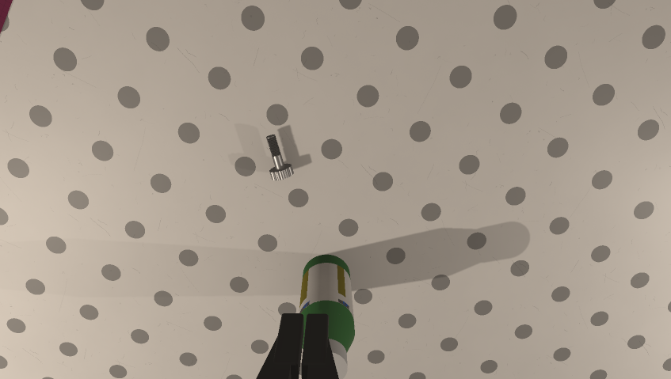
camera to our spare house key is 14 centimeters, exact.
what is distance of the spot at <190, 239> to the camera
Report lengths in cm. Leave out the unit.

40

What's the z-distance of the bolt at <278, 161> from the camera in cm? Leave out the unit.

36.1

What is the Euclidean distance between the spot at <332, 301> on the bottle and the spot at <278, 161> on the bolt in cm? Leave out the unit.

11.9

